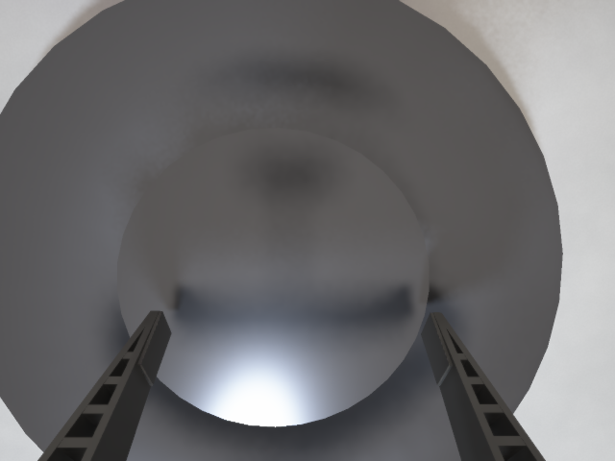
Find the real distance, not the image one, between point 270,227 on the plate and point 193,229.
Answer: 31 mm
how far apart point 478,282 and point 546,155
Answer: 61 mm
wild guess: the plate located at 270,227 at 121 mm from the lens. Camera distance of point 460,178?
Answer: 125 mm
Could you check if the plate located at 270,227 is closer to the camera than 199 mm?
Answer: yes
